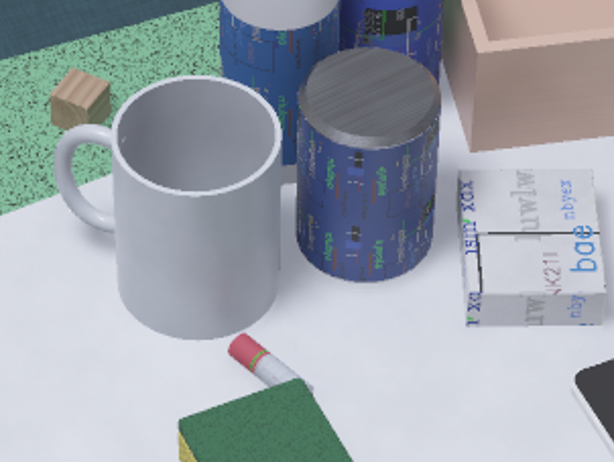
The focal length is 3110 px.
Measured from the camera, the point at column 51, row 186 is 1.7 m away.
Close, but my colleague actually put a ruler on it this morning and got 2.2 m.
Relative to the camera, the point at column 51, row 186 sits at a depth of 2.2 m.
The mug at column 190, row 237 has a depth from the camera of 2 m.
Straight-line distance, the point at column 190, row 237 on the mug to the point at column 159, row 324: 0.1 m.
